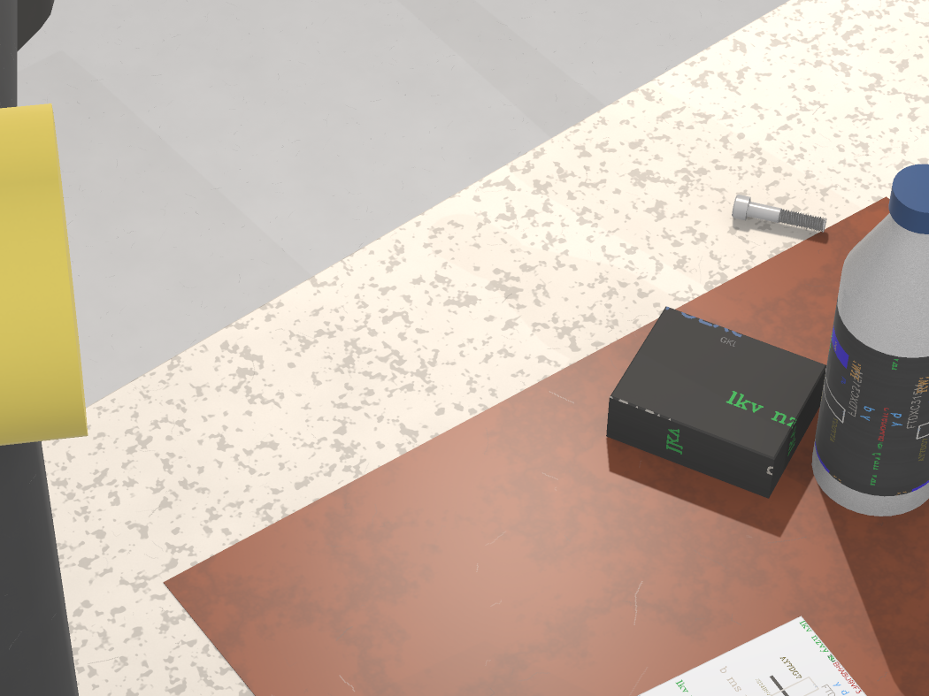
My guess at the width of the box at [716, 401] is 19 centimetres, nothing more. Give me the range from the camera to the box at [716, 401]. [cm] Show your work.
Physical size ≈ 8.9 cm
Endpoints: (628, 367), (804, 434)
Size in the image = √((804 - 628)² + (434 - 367)²) = 188 px
Focal length ≈ 2980 px
Distance from the camera = focal length × physical size / size in the image = 2980 × 8.9 / 188 = 141.1 cm
